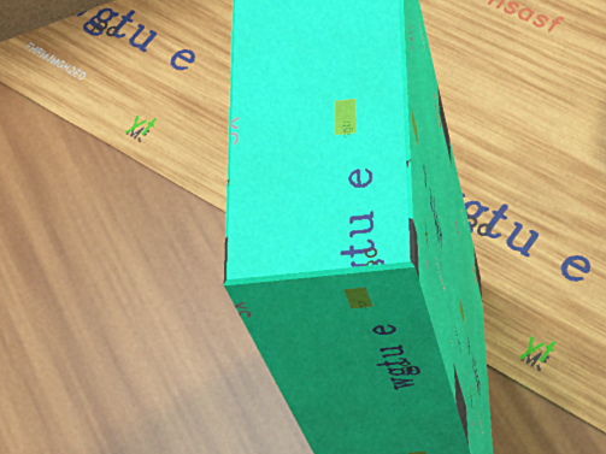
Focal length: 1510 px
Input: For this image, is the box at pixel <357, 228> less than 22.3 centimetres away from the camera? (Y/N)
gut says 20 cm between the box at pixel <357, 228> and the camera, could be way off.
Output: N
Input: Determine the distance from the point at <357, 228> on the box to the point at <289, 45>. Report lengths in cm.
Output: 4.6
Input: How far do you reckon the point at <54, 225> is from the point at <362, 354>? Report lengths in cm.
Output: 22
